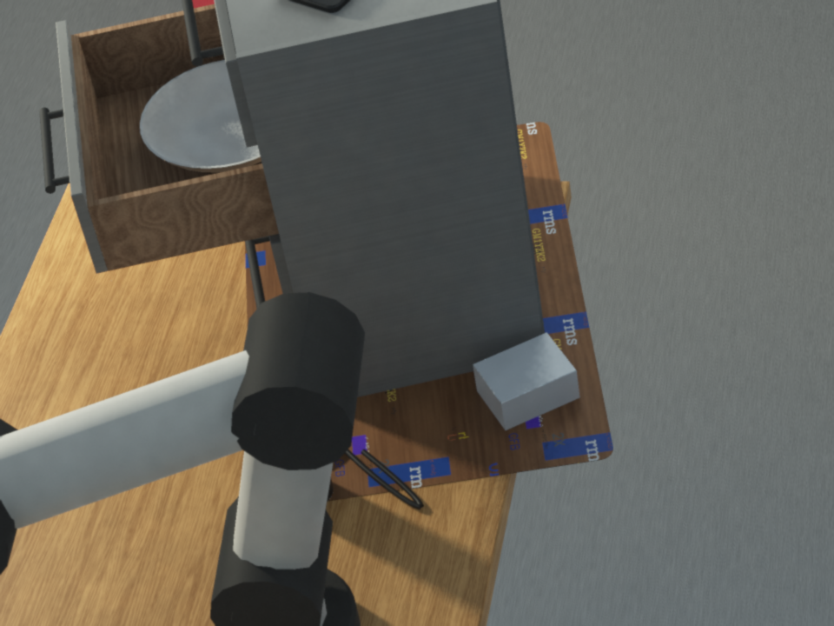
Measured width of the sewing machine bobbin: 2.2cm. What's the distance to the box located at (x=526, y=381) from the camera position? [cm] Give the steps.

Physical size ≈ 10.0 cm
Edge pixels: (484, 399), (569, 362)
Size in the image = √((569 − 484)² + (399 − 362)²) = 93 px
Focal length ≈ 2150 px
Distance from the camera = focal length × physical size ÷ size in the image = 2150 × 10.0 ÷ 93 = 231.2 cm
